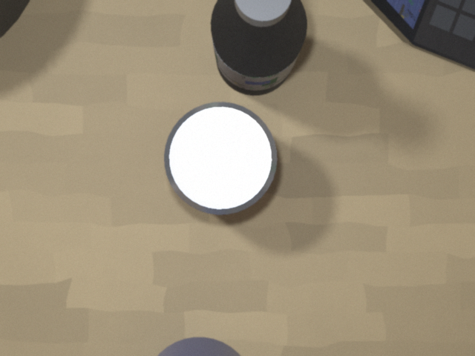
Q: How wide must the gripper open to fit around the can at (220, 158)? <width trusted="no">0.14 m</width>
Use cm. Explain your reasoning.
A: Distance: about 58.0 cm
Endpoints: (164, 158), (276, 158)
Apparent size = 276 - 164 = 112 px
Focal length: about 890 px
Physical size = distance * apparent size / focal length = 58.0 * 112 / 890 = 7.3 cm
